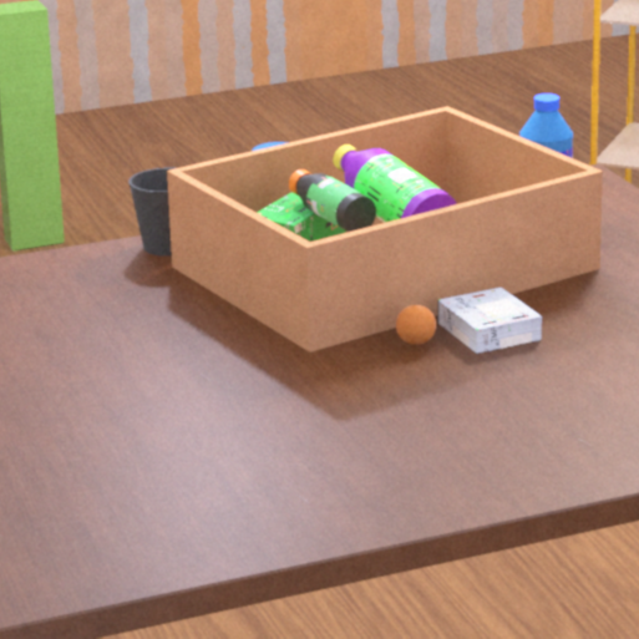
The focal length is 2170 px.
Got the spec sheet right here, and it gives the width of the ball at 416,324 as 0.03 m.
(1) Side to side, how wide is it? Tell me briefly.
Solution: 0.03 m
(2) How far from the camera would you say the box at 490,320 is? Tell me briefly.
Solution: That's 1.69 m.
